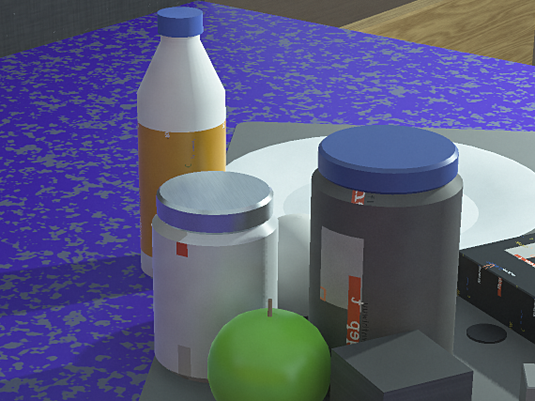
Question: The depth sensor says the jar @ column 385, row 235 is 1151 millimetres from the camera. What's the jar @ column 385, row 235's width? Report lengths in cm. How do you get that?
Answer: Distance from the camera = 115.1 cm (as stated)
Opposite edges: (310, 239), (459, 242)
Apparent size = √((459 − 310)² + (242 − 239)²) = 149 px
Focal length ≈ 1510 px
Real size = distance from the camera × apparent size / focal length = 115.1 × 149 / 1510 = 11.4 cm
